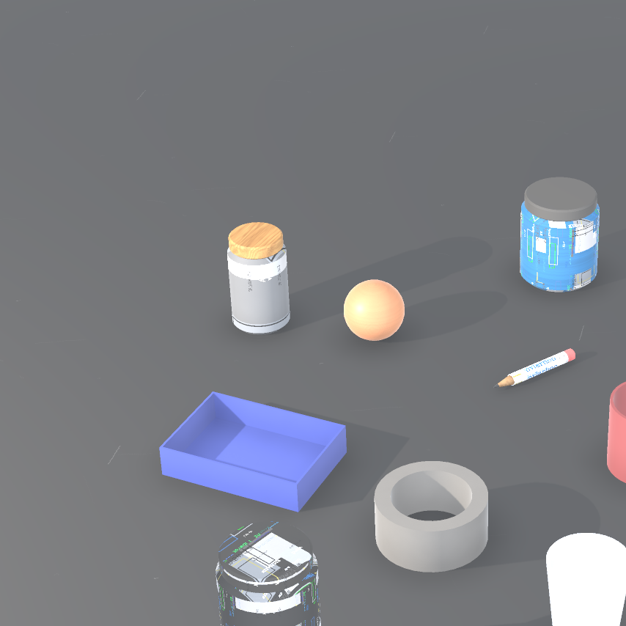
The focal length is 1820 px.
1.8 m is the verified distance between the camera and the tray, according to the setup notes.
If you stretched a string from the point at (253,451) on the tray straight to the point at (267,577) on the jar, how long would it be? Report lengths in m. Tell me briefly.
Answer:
Straight line: 0.4 m.
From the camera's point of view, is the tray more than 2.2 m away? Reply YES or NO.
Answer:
NO
